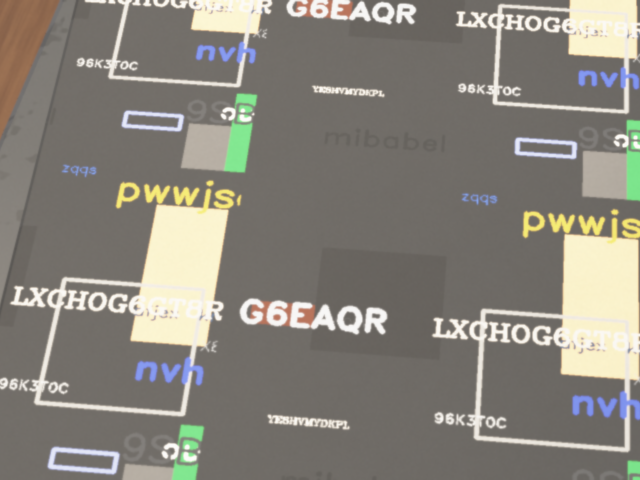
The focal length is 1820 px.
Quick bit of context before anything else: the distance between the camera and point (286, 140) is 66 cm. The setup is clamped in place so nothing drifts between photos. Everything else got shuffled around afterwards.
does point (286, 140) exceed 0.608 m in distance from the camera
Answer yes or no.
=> Yes.
